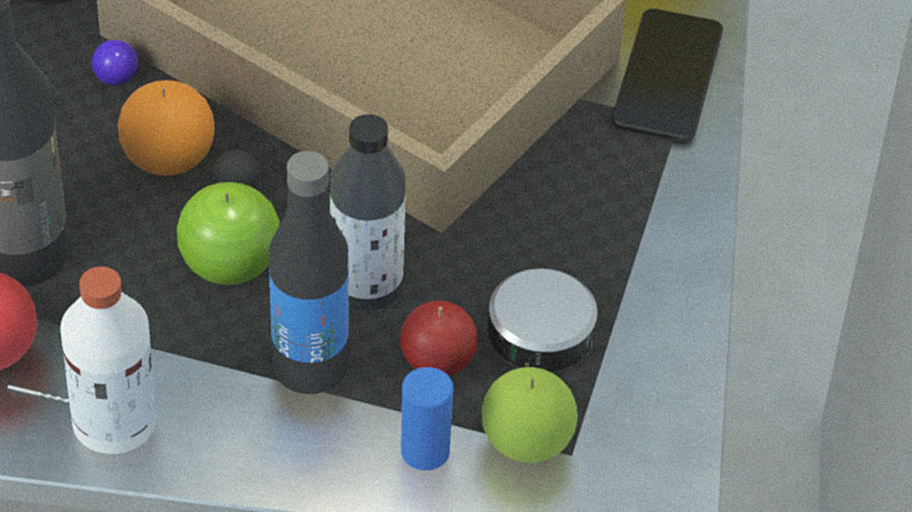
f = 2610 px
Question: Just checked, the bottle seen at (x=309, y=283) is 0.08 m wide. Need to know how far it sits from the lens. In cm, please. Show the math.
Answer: Physical span ~ 8.0 cm (your figure)
Edges: (269, 272), (348, 272)
Apparent span = 348 - 269 = 79 px
Distance from the camera = focal length * physical span / apparent span = 2610 * 8.0 / 79 = 264.3 cm
